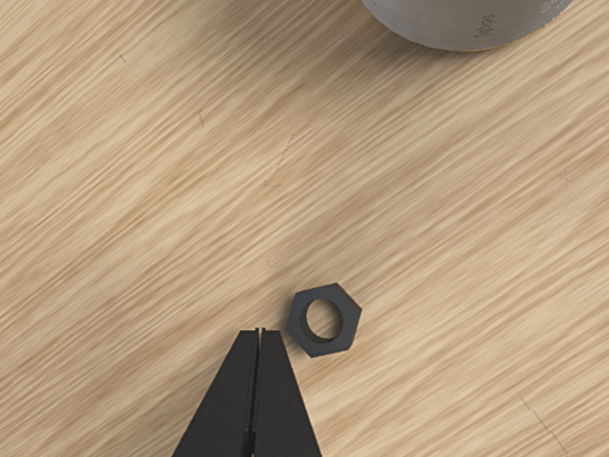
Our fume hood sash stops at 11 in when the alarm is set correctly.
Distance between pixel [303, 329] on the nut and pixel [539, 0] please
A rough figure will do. 4 in
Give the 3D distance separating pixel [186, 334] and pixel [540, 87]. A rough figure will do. 5 in
